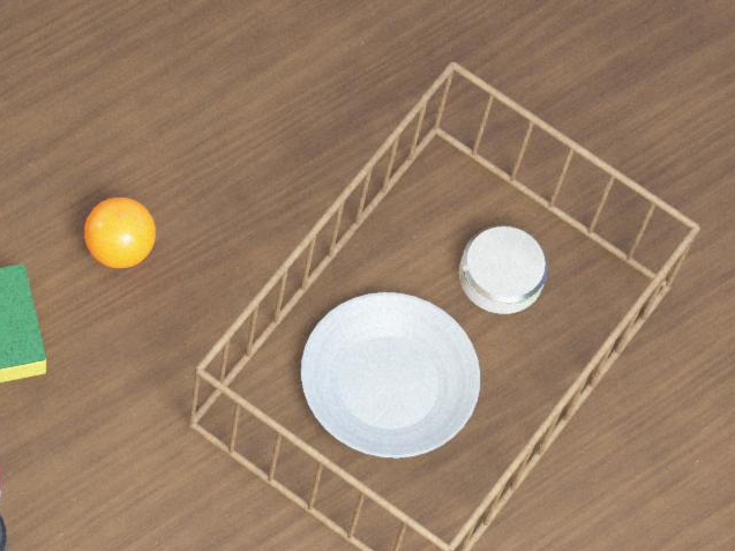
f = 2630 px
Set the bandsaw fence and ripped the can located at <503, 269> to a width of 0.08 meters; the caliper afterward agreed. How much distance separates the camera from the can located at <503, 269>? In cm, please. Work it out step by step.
True size = 8.0 cm (from the question)
Edge pixels: (463, 256), (543, 282)
Apparent size = sqrt((543 - 463)**2 + (282 - 256)**2) = 84 px
Distance = focal length * true size / apparent size = 2630 * 8.0 / 84 = 250.5 cm
